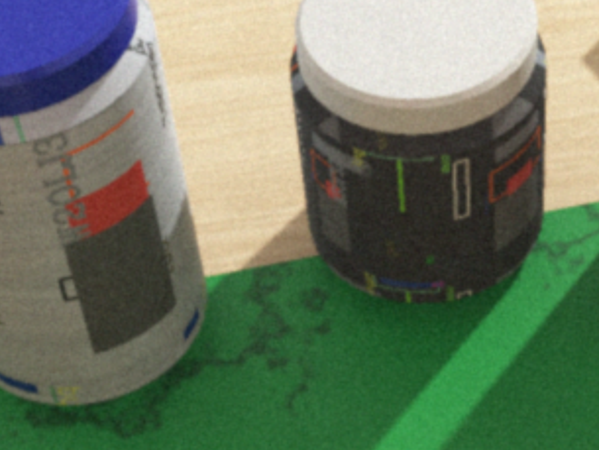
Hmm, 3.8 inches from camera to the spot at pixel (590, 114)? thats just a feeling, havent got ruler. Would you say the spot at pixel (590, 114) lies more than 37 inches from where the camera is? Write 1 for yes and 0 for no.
0

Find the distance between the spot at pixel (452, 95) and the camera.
Approx. 21.3 inches

